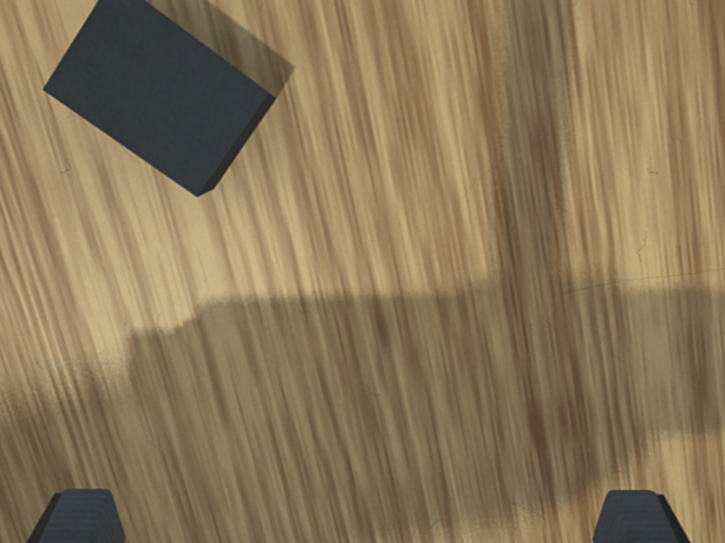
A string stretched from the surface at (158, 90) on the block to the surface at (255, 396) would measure 7.7 centimetres.
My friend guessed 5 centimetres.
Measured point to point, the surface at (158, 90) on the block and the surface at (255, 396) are 7.7 centimetres apart.
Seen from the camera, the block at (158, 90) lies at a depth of 12.5 centimetres.
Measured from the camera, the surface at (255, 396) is 16.1 centimetres away.
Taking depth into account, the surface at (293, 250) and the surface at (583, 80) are 7.9 centimetres apart.
